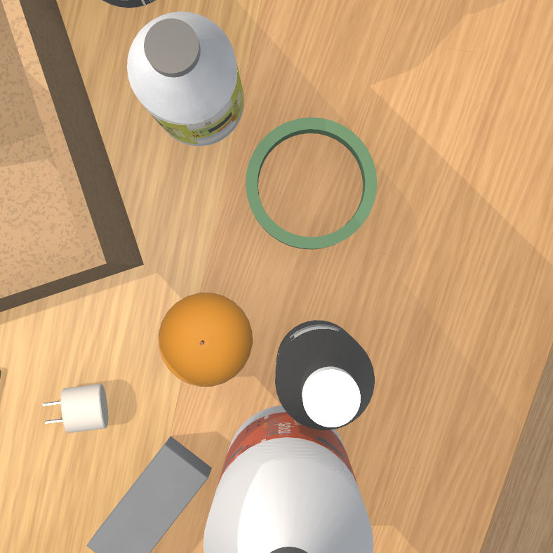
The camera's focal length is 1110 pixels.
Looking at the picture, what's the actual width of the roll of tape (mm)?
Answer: about 92 mm
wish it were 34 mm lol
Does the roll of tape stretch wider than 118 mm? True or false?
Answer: false
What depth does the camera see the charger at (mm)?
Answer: about 776 mm
